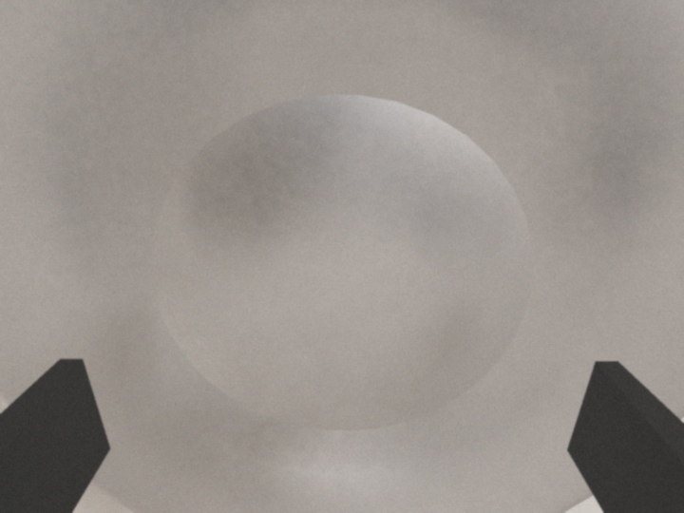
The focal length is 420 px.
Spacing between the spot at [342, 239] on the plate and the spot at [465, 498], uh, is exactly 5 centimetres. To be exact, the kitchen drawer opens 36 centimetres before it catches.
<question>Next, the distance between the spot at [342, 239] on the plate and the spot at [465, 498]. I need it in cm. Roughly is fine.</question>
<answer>It's 5 centimetres.</answer>
